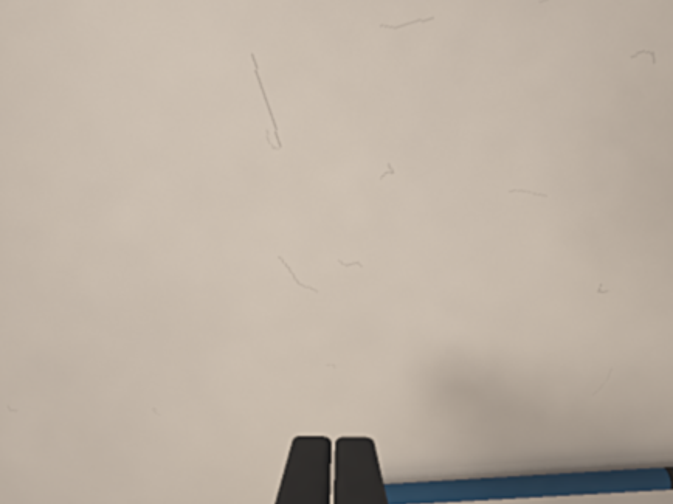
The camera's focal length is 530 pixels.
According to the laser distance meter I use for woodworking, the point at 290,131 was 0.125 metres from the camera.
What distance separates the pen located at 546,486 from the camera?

0.158 metres.

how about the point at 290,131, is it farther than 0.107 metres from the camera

Yes.

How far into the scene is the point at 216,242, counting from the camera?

0.138 metres.

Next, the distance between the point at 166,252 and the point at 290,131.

0.046 metres.

